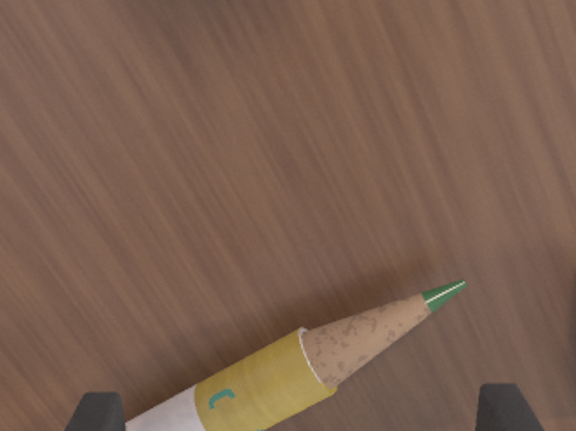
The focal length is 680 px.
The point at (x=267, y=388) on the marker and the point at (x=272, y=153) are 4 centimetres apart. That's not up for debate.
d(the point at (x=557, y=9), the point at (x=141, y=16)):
6 centimetres.
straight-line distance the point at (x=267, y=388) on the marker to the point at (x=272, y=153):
4 centimetres.
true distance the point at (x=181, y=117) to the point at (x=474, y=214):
5 centimetres.
